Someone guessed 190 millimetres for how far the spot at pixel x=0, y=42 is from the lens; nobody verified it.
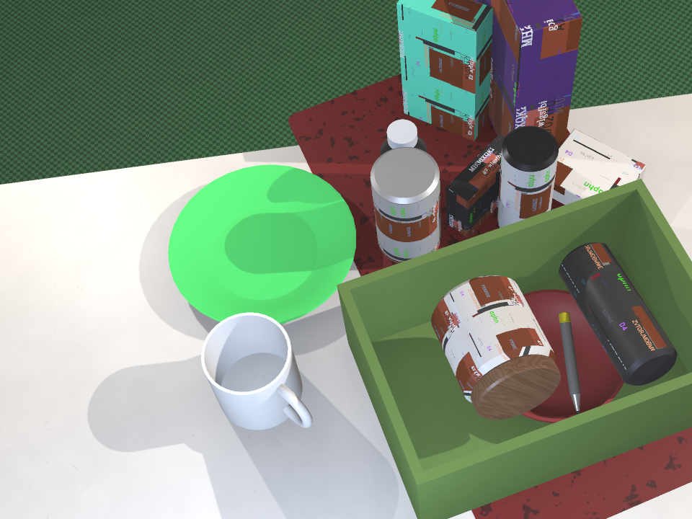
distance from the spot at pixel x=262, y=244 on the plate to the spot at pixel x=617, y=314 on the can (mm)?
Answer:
380 millimetres.
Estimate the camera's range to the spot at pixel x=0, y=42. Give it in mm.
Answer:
2615 millimetres.
